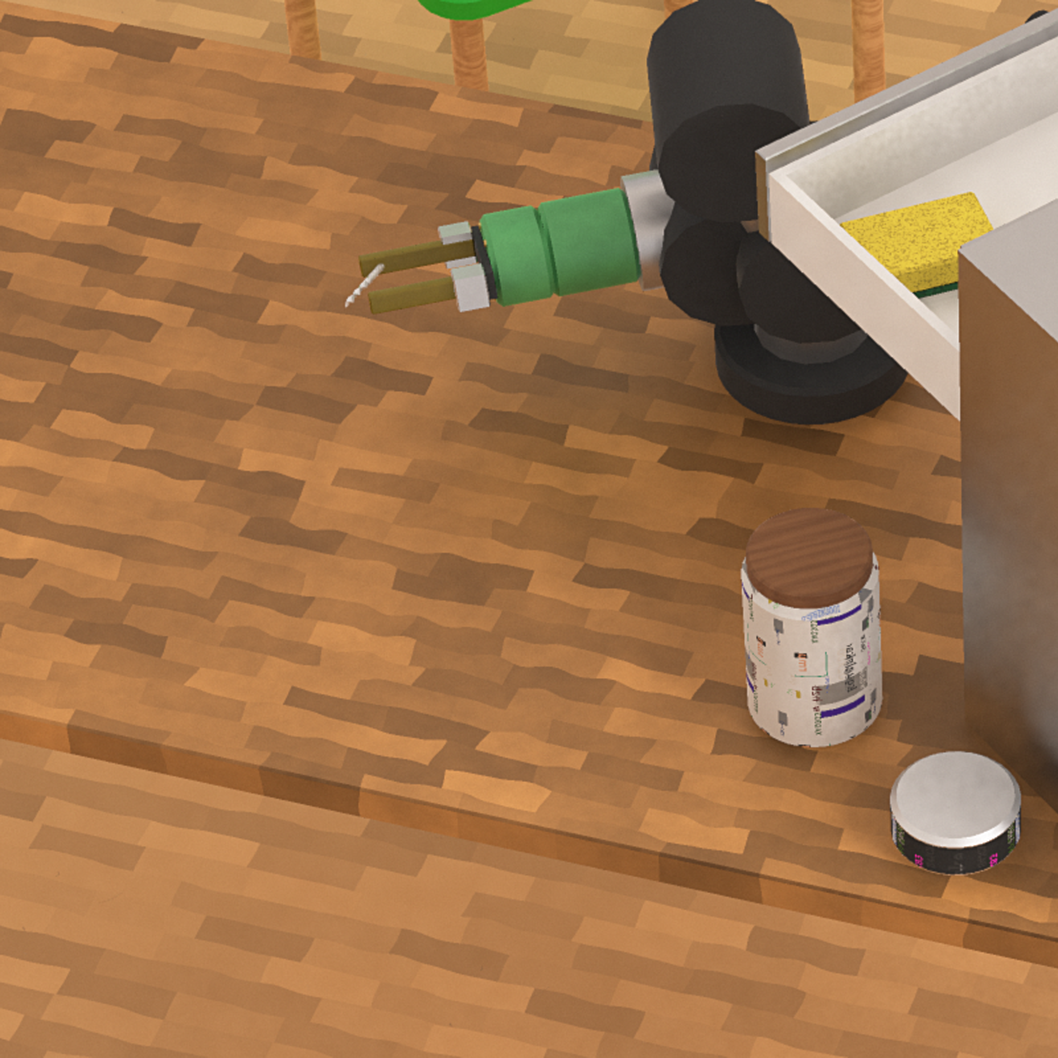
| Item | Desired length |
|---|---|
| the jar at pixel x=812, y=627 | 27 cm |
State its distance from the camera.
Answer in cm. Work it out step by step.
Real span ≈ 16.1 cm
Opposite edges: (808, 508), (815, 746)
Apparent span = √((815 − 808)² + (746 − 508)²) = 238 px
Focal length ≈ 5930 px
Depth = focal length × real span / apparent span = 5930 × 16.1 / 238 = 401.1 cm
